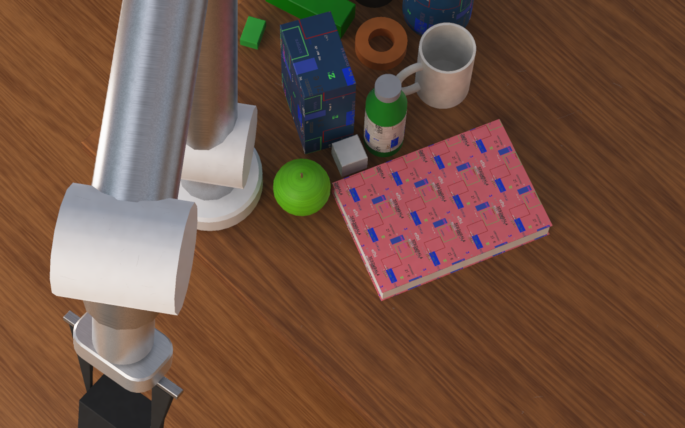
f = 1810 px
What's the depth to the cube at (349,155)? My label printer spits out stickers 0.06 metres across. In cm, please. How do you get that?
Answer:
True size ≈ 3.7 cm
Edges: (334, 160), (364, 150)
Size in pixels = √((364 - 334)² + (160 - 150)²) = 32 px
Distance from the camera = focal length × true size / size in pixels = 1810 × 3.7 / 32 = 209.3 cm
